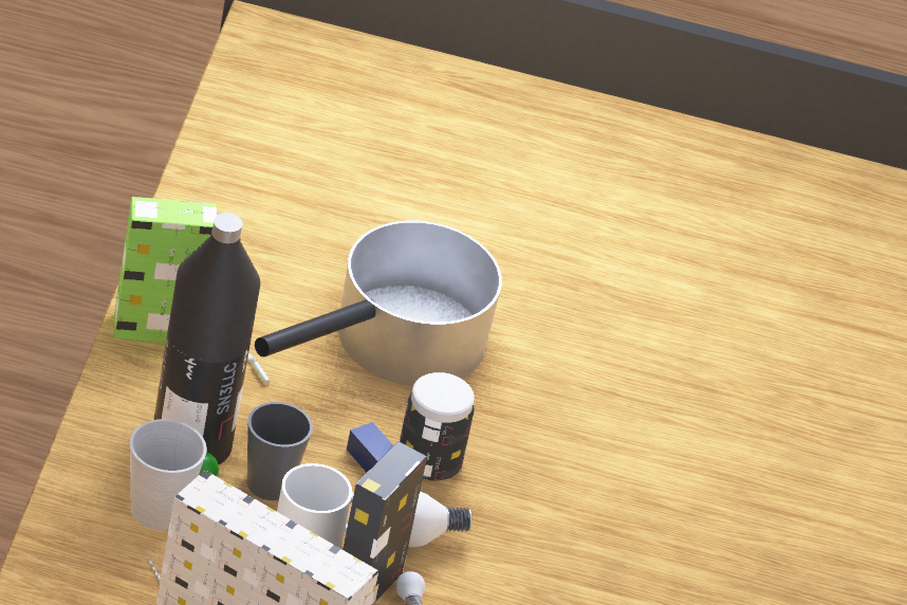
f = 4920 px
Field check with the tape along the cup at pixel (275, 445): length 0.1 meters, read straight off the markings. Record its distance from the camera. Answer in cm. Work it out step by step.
True size: about 10.0 cm (your figure)
Endpoints: (280, 402), (280, 496)
Apparent size = 496 - 402 = 94 px
Distance = focal length * true size / apparent size = 4920 * 10.0 / 94 = 523.4 cm
